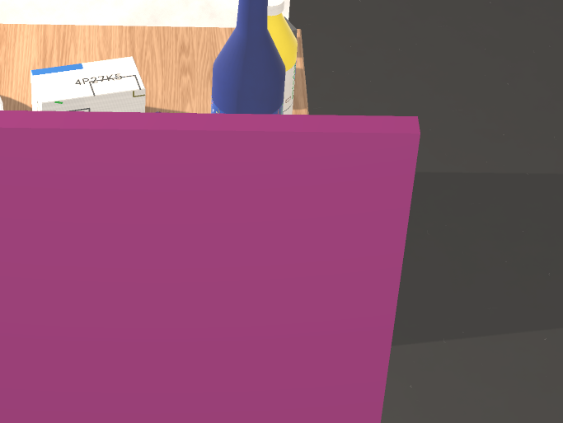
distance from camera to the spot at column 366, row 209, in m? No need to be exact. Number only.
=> 1.5
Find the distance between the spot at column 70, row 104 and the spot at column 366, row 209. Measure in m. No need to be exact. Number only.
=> 0.7
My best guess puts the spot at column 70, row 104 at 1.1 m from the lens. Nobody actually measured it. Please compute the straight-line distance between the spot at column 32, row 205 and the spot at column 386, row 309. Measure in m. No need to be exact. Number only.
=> 0.3
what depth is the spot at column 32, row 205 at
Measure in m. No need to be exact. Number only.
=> 1.4
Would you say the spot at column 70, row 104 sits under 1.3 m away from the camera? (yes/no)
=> no
